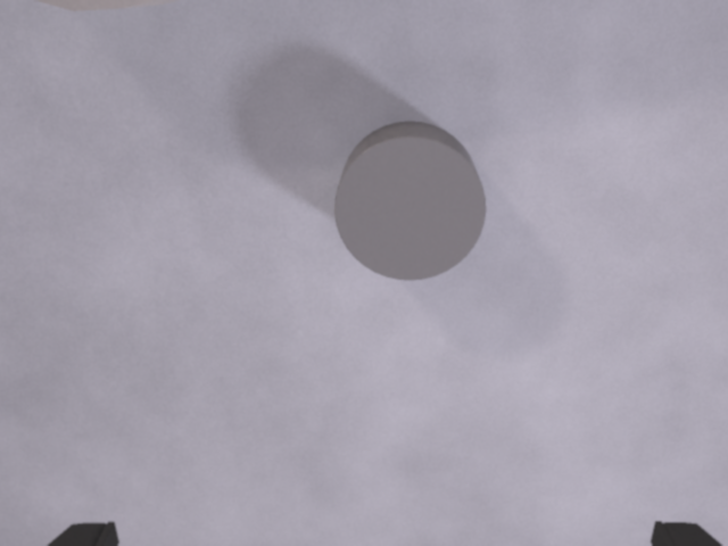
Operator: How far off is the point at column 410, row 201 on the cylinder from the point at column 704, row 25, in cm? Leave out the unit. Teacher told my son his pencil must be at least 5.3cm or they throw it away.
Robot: 9.4
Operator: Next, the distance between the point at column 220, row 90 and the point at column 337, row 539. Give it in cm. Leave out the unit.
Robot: 17.6
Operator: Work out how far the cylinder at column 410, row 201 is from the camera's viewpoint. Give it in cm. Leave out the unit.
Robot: 17.8
